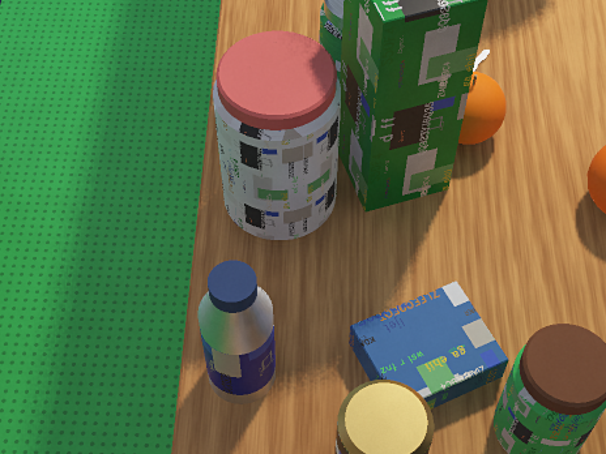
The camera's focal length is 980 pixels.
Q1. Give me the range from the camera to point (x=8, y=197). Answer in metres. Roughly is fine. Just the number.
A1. 1.68

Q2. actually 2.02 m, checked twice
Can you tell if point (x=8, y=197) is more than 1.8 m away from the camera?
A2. Yep.

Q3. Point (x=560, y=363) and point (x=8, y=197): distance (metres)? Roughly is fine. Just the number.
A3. 1.54

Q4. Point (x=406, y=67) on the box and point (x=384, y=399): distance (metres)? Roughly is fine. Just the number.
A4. 0.28

